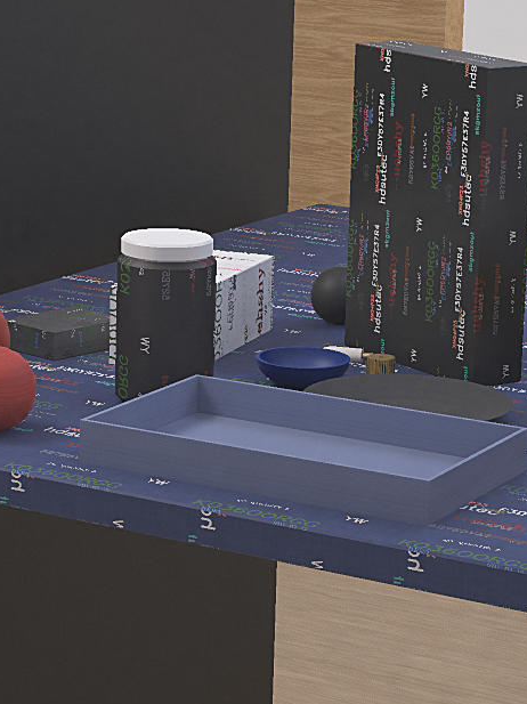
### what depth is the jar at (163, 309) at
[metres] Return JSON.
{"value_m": 2.19}

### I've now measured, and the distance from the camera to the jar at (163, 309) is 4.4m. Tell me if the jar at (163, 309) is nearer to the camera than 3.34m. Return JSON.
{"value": false}

